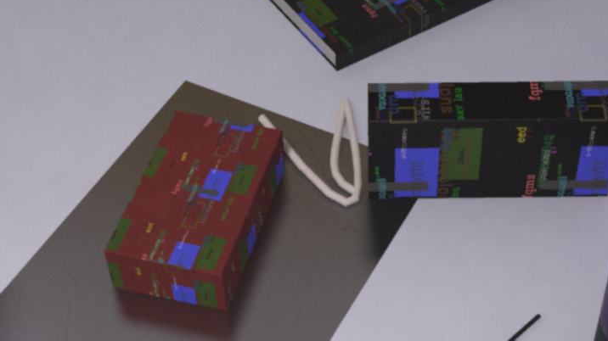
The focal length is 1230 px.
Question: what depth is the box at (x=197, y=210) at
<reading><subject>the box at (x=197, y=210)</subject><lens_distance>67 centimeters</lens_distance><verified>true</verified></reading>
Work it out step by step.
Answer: Depth = 67.0 cm (as stated)
There's nothing to calculate: the depth is 67.0 cm.
